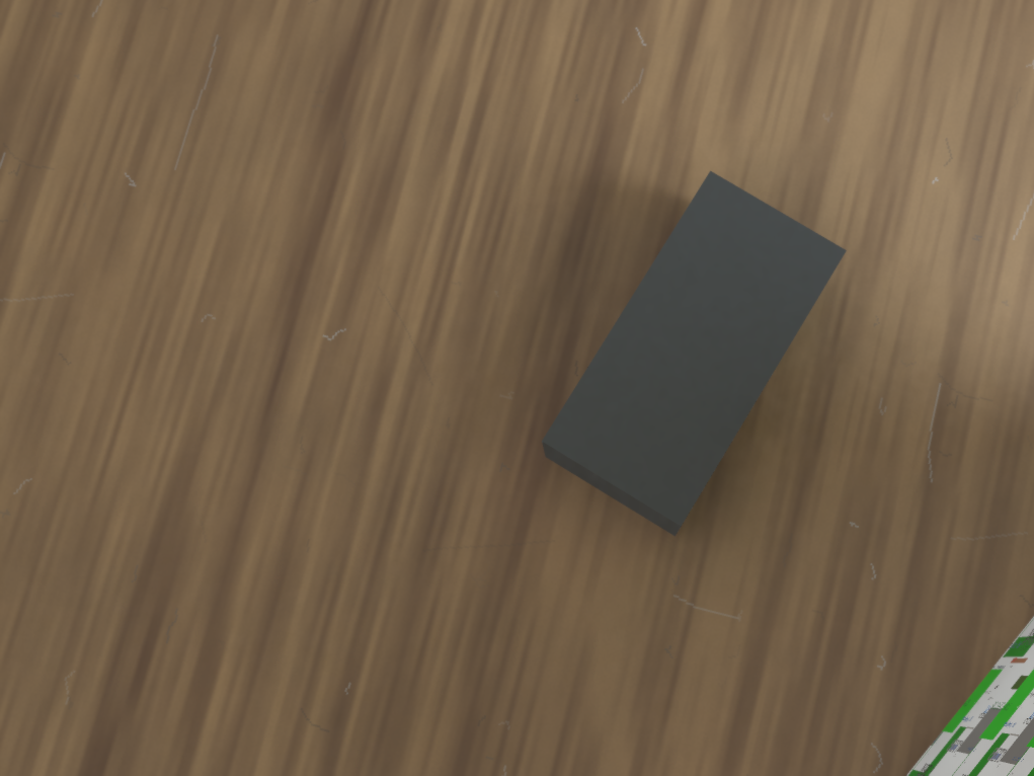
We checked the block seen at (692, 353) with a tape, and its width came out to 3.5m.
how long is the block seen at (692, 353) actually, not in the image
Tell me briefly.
I'd put the block seen at (692, 353) at 0.101m.
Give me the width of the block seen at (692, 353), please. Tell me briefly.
3.5m can't be right. It looks like about 0.048m.
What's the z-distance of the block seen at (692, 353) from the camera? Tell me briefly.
0.512m from the camera.
